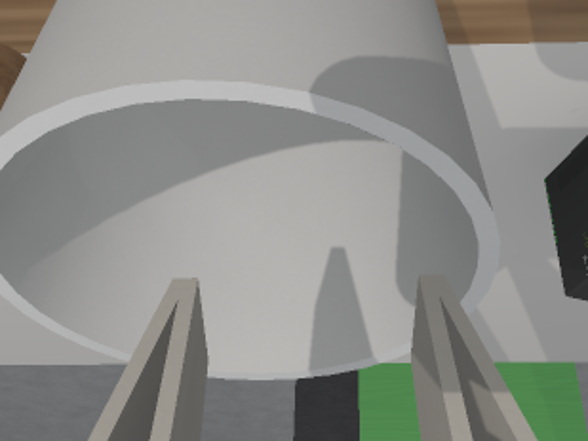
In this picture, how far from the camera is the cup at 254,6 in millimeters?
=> That's 101 millimetres.
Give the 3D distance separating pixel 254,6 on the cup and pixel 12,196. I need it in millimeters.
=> Around 52 millimetres, point to point.
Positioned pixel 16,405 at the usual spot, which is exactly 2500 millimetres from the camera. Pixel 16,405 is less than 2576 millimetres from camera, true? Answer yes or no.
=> Yes
